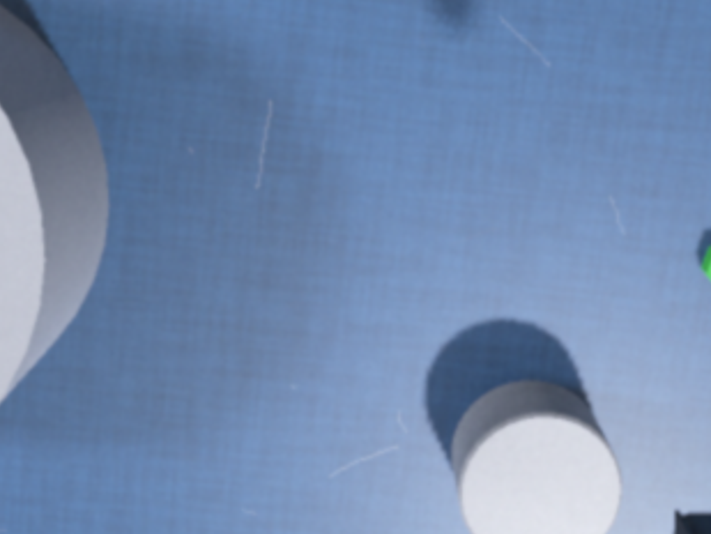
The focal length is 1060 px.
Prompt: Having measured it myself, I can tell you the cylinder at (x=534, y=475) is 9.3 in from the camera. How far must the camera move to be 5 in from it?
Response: Going by the figure you gave, it's 4.3 in.

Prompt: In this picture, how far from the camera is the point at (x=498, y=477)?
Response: In camera coordinates, the point at (x=498, y=477) has a depth of 9.3 in.

